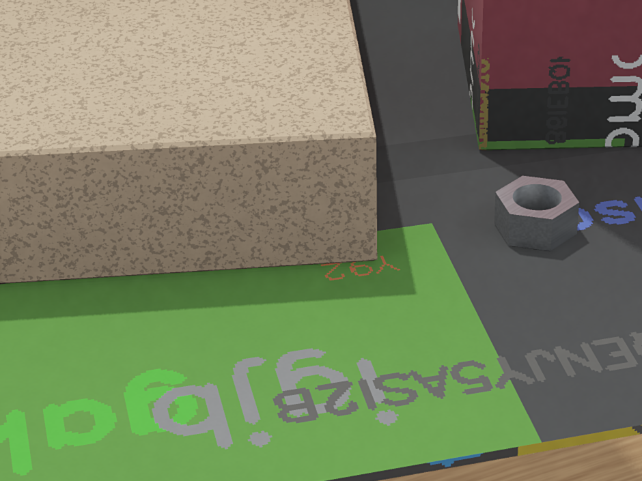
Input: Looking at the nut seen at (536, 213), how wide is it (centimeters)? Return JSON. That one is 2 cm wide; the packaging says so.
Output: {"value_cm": 2}
